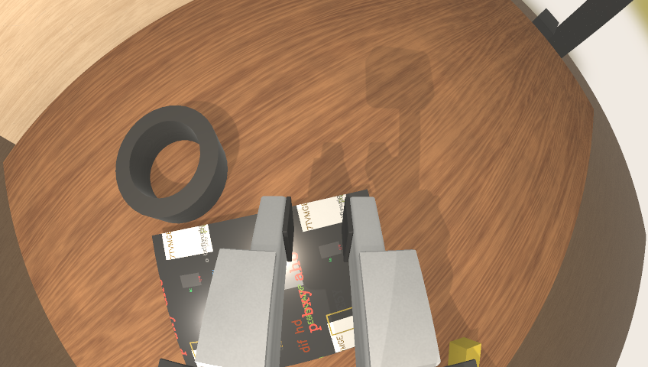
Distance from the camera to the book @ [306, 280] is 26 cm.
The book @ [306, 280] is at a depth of 26 cm.
